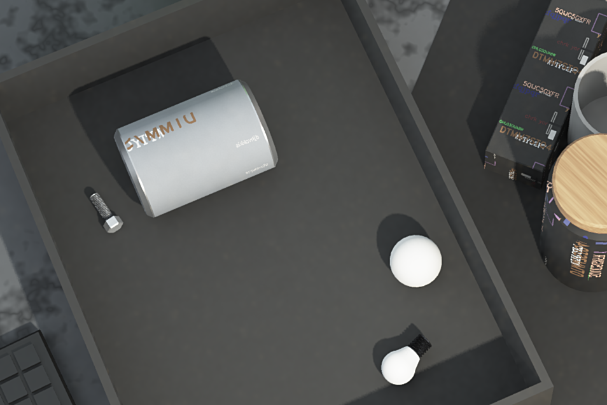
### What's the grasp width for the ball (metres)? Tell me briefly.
0.04m, roughly.

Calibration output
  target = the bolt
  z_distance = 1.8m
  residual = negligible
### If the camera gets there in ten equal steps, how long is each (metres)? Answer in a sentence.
It works out to 0.18m.

